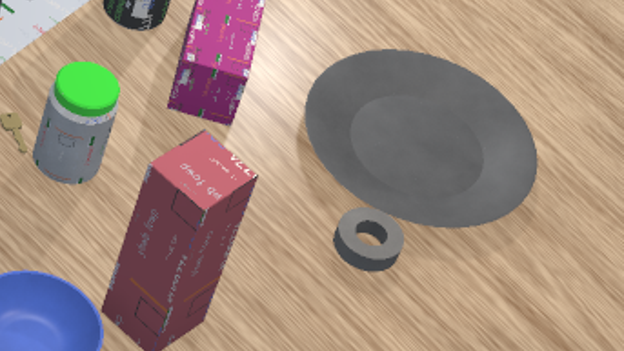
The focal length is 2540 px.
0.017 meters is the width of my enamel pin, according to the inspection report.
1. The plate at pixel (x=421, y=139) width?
approximately 0.24 meters
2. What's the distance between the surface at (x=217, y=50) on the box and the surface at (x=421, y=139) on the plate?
approximately 0.24 meters
